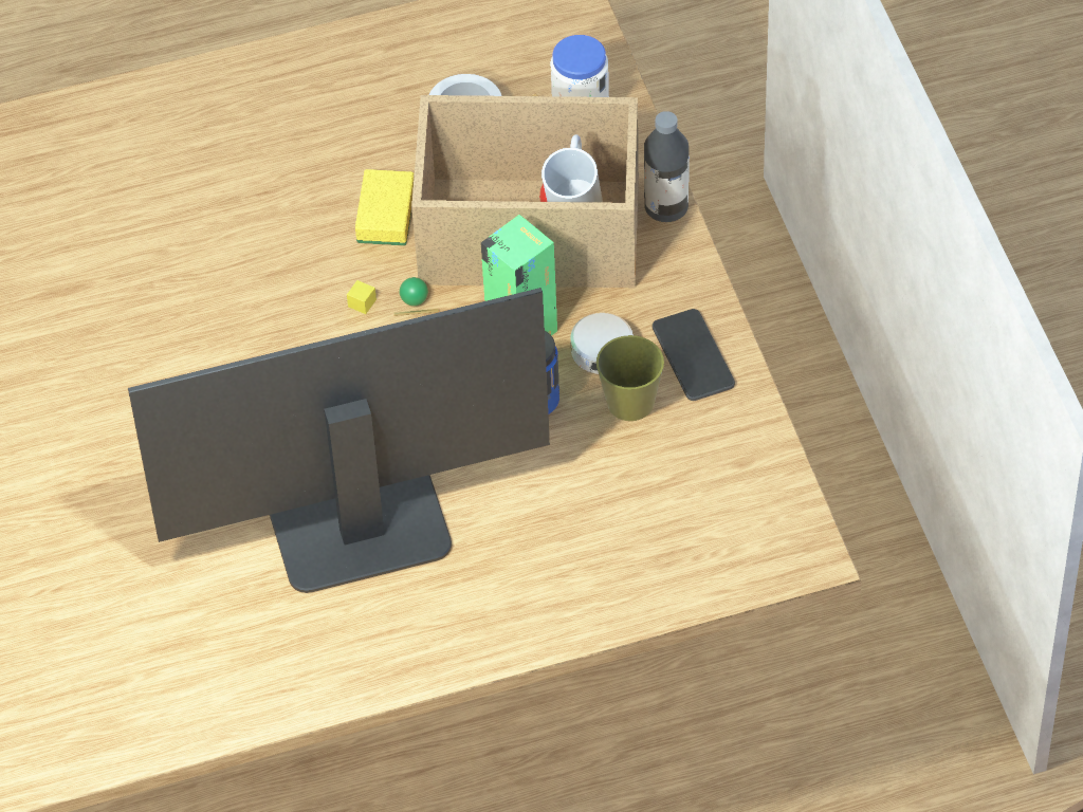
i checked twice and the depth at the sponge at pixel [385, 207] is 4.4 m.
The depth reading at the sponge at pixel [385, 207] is 4.4 m.
